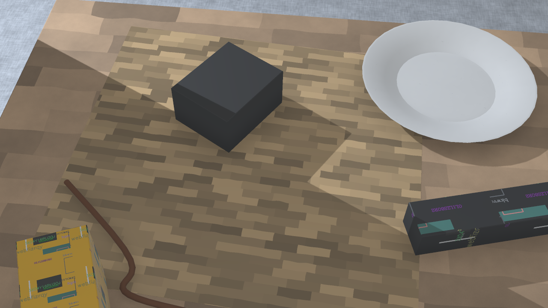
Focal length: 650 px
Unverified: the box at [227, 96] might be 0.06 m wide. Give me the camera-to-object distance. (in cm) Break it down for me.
Physical span ~ 12.6 cm
Edges: (191, 129), (263, 60)
Span in the image = sqrt((263 - 191)**2 + (129 - 60)**2) = 100 px
Depth = focal length * physical span / span in the image = 650 * 12.6 / 100 = 81.9 cm
